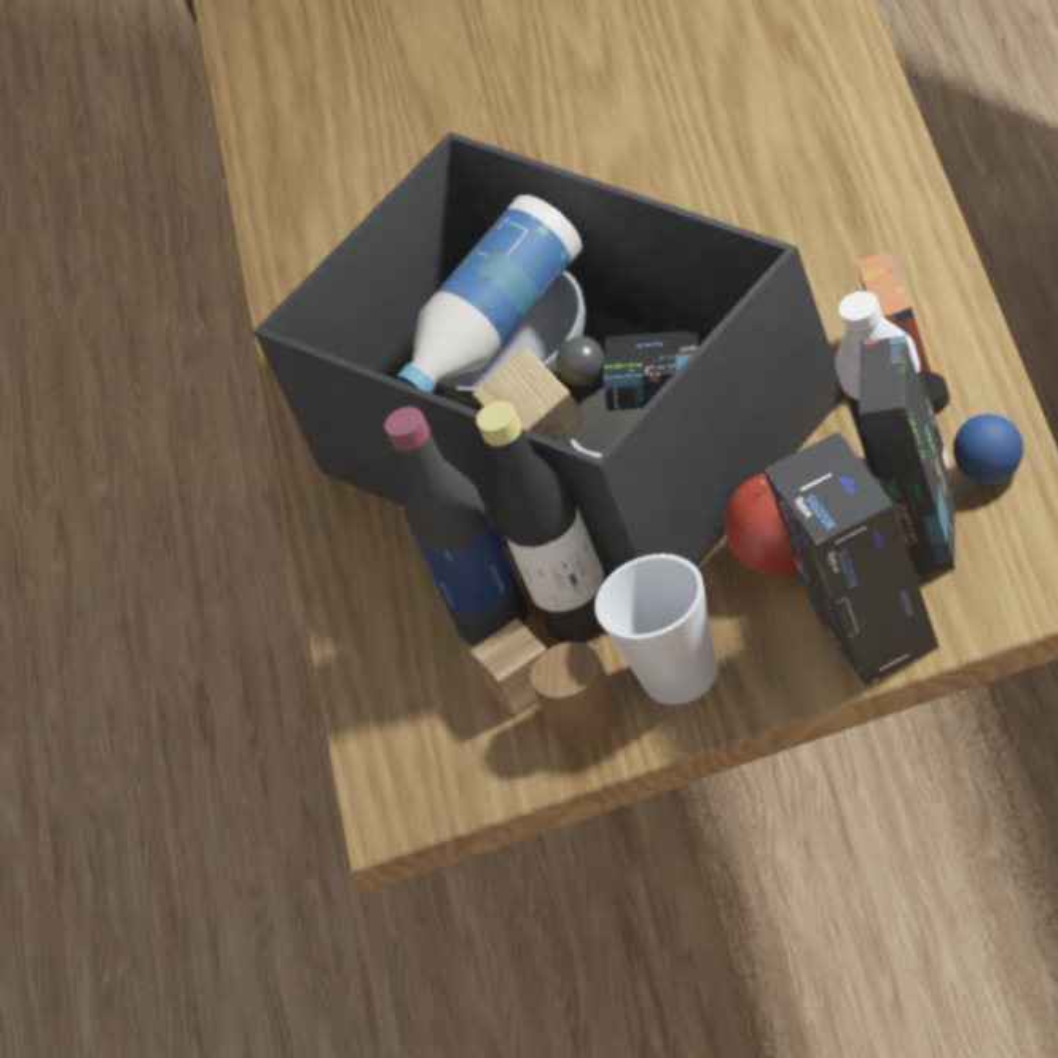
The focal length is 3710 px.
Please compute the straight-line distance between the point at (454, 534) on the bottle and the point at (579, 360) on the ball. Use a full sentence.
A straight line from the point at (454, 534) on the bottle to the point at (579, 360) on the ball would be 19 cm long.

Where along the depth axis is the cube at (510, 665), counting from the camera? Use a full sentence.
Seen from the camera, the cube at (510, 665) lies at a depth of 289 cm.

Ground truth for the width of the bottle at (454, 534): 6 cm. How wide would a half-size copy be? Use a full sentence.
Going by the figure you gave, it's 3 cm.

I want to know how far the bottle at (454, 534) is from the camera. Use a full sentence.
The bottle at (454, 534) sits 291 cm from the camera.

